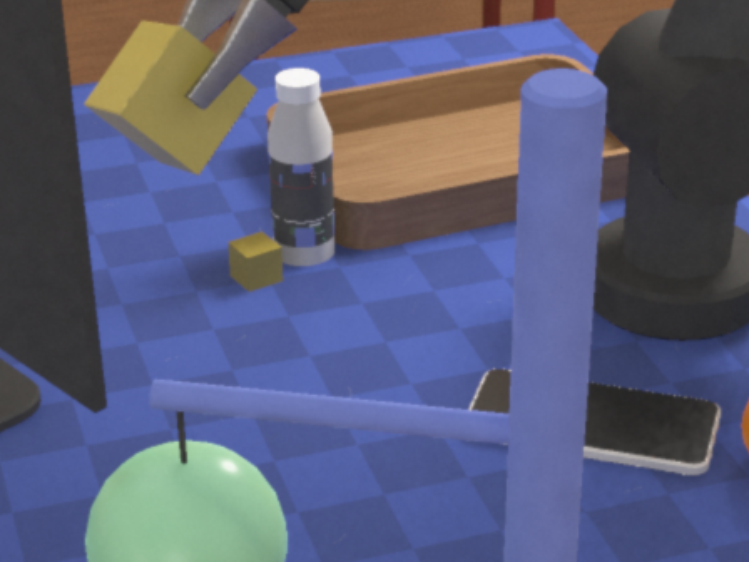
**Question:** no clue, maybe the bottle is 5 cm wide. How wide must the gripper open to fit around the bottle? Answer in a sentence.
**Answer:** The true width of the bottle is 4.3 cm.

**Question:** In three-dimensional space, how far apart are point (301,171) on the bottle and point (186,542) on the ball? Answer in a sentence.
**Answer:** In the real scene, point (301,171) on the bottle and point (186,542) on the ball are separated by 69.7 cm, point to point.

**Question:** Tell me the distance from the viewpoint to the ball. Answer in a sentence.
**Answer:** The ball is at a depth of 55.7 cm.

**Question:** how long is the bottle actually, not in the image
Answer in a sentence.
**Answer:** The span of the bottle along its longest direction is 14.1 cm.

